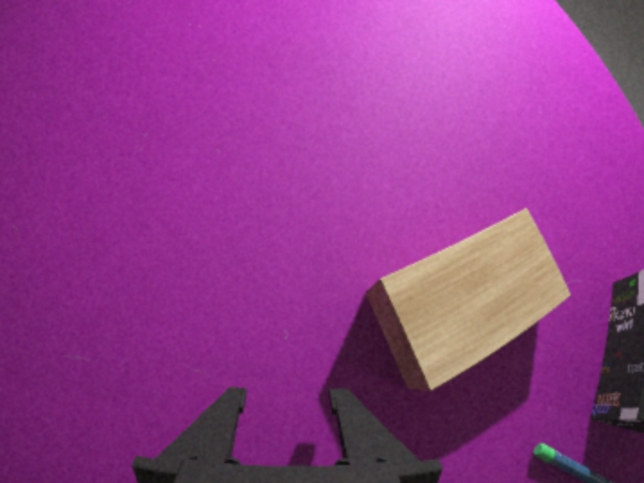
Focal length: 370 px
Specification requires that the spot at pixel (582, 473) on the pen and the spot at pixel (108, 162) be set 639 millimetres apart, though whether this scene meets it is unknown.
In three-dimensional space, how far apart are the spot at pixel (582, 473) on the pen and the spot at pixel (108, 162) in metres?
0.375
